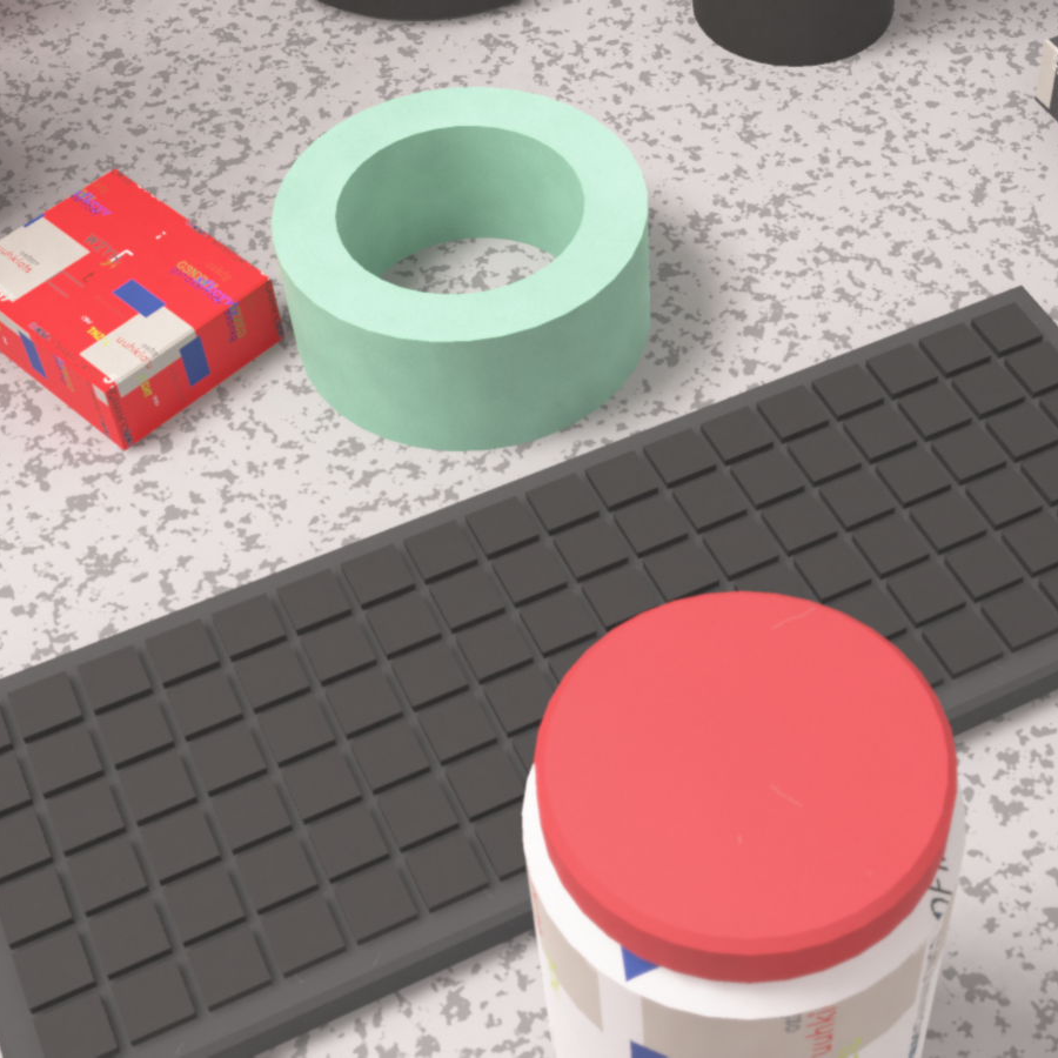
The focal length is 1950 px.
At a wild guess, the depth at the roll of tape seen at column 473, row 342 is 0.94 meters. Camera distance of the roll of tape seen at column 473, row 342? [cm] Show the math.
Actual span ≈ 10.9 cm
Opposite edges: (281, 274), (648, 264)
Apparent span = sqrt((648 - 281)^2 + (274 - 264)^2) = 367 px
Distance from the camera = focal length * actual span / apparent span = 1950 * 10.9 / 367 = 57.9 cm
